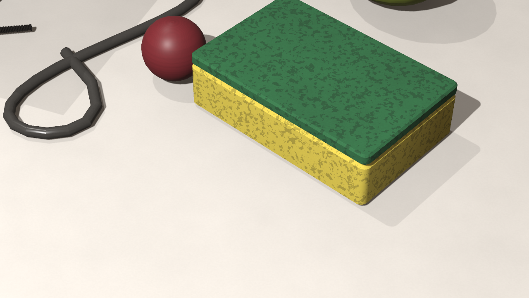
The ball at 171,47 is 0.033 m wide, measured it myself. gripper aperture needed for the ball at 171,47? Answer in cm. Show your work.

Actual size ≈ 3.3 cm (as stated)
There's nothing to calculate: the width is 3.3 cm.
